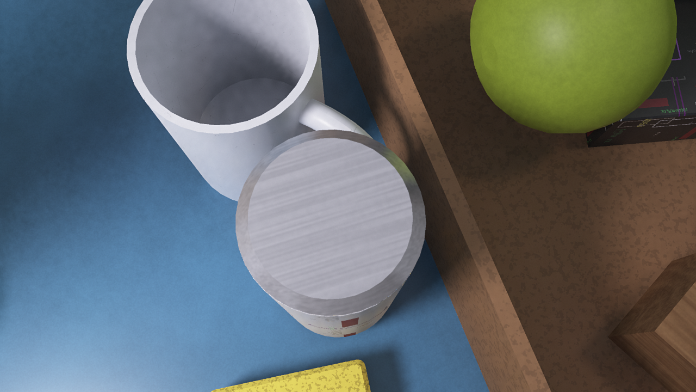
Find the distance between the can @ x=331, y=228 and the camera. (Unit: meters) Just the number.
0.18
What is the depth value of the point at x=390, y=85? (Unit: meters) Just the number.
0.27
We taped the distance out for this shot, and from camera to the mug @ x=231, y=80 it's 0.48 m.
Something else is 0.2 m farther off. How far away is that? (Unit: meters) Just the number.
0.68
